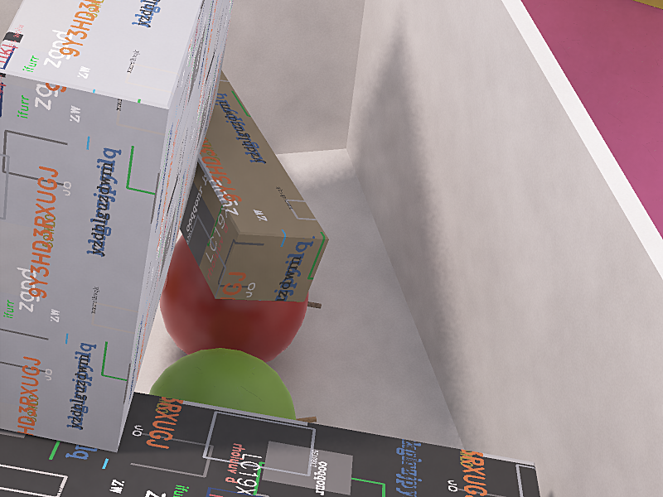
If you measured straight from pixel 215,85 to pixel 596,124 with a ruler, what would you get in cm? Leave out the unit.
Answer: 147.1
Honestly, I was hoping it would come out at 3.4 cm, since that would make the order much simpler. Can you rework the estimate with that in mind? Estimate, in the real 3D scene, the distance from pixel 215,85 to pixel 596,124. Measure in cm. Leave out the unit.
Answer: 147.1
